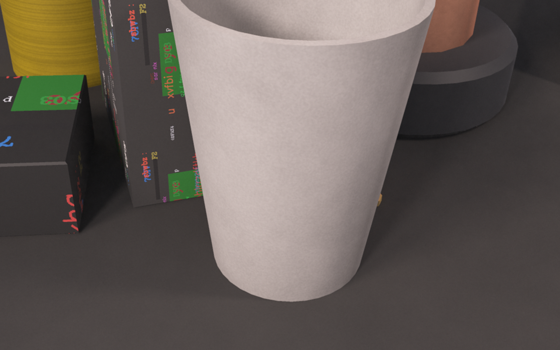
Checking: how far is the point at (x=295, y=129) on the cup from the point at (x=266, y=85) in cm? 1.6
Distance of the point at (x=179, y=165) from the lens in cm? 29.9
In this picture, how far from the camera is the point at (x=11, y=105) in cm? 30.2
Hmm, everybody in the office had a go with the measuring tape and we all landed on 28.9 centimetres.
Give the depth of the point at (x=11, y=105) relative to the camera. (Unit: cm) 28.9
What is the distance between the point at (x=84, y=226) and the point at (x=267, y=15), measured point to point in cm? 10.5
